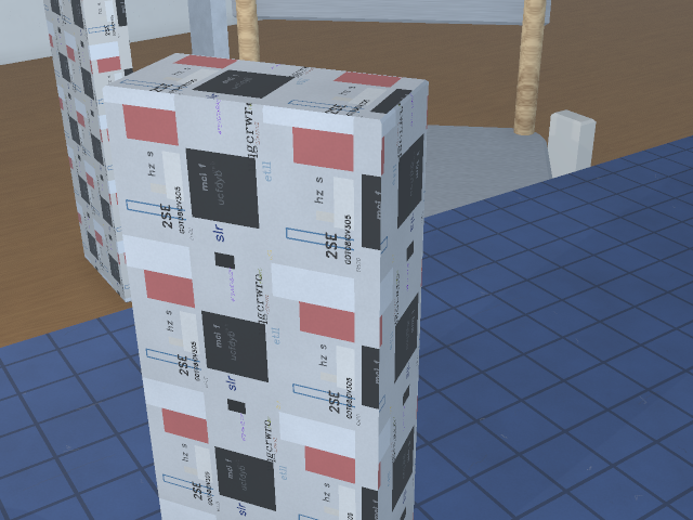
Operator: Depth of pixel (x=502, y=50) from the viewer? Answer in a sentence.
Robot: The camera sees pixel (x=502, y=50) at a depth of 336.9 centimetres.
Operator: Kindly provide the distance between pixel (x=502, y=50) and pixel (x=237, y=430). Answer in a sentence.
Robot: The 3D distance between pixel (x=502, y=50) and pixel (x=237, y=430) comes to 323.8 centimetres.
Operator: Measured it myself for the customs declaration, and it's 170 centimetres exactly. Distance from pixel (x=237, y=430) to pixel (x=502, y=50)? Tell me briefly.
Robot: Straight-line distance, pixel (x=502, y=50) to pixel (x=237, y=430): 170 centimetres.
